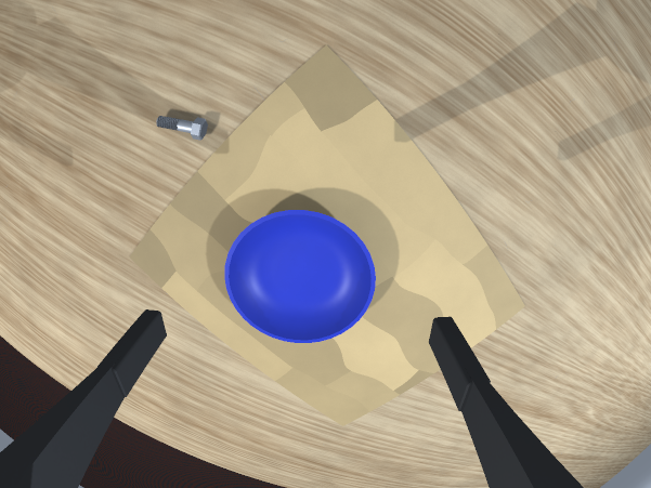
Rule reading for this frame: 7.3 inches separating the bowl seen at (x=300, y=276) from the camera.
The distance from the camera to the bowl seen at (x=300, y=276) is 7.3 inches.
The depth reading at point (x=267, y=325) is 7.3 inches.
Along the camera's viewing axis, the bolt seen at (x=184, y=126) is 5.9 inches out.
